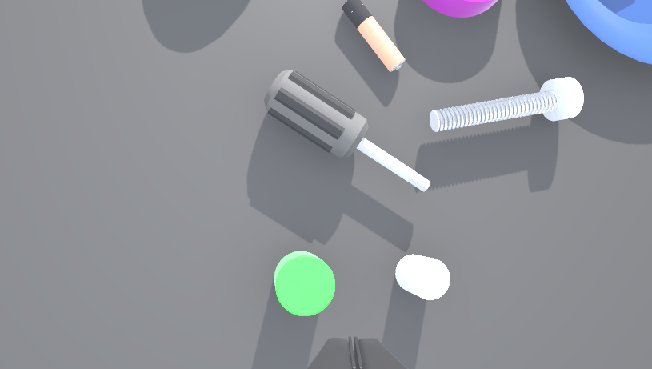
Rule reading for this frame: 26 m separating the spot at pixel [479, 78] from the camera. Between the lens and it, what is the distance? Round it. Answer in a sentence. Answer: It looks closer to 26 cm, so I'd double-check that 26 m.
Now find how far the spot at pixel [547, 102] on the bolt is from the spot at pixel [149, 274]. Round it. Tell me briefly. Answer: roughly 23 cm
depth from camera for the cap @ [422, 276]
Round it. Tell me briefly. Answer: Close to 22 cm.
